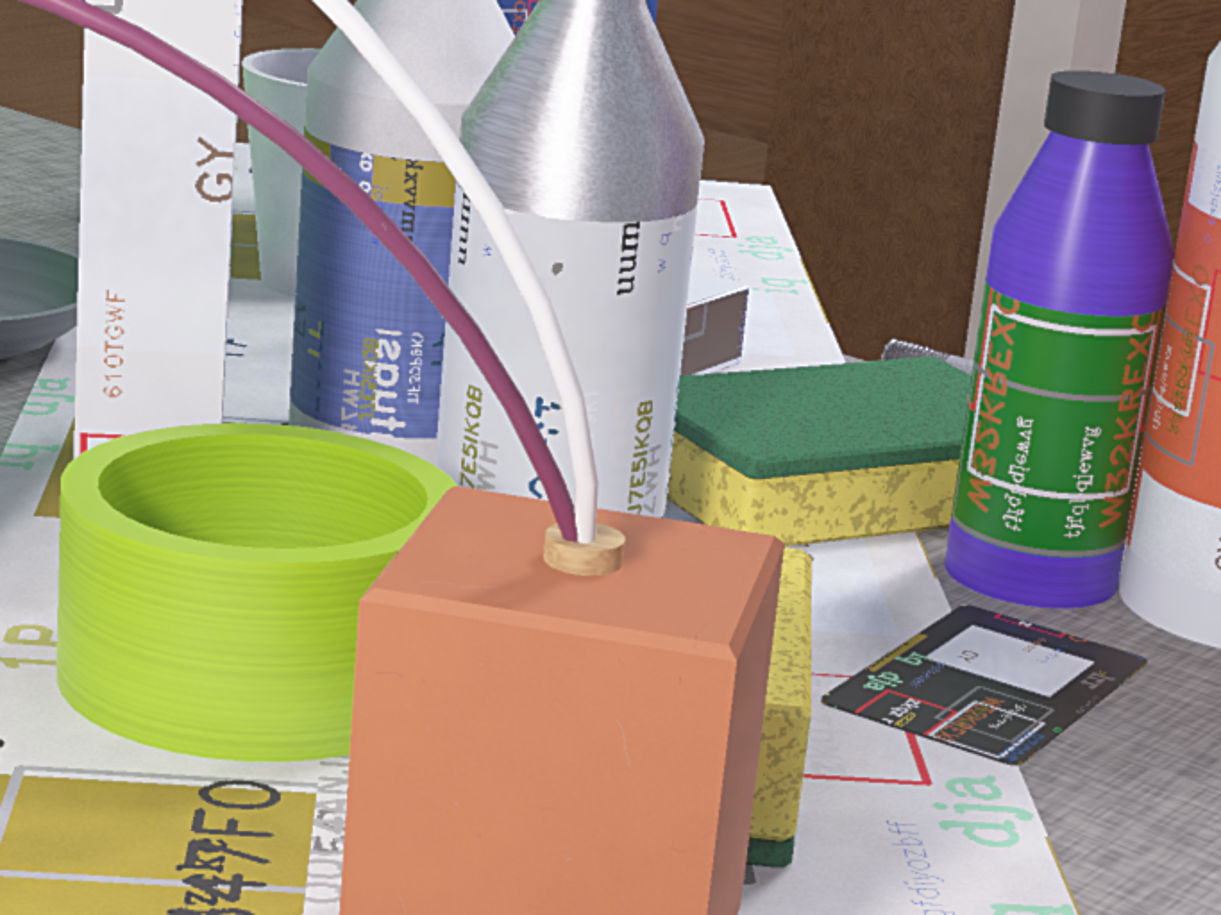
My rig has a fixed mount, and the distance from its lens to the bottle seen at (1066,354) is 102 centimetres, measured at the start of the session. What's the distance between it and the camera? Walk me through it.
Distance from the camera ≈ 102.0 cm (your figure)
No estimate is needed, so the answer is 102.0 cm.
